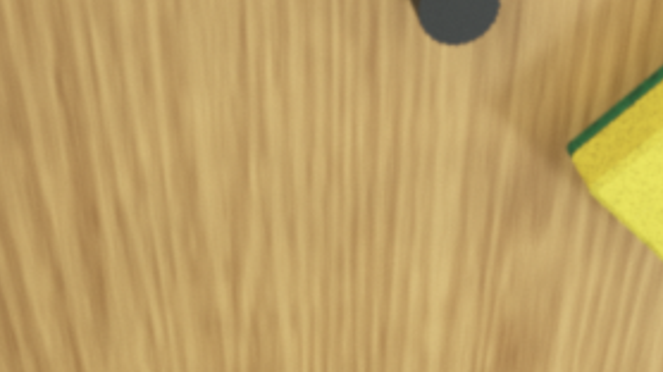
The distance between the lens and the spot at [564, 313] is 43.6 centimetres.
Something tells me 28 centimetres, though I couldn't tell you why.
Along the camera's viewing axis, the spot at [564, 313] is 43.6 centimetres out.
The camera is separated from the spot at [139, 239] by 39.6 centimetres.
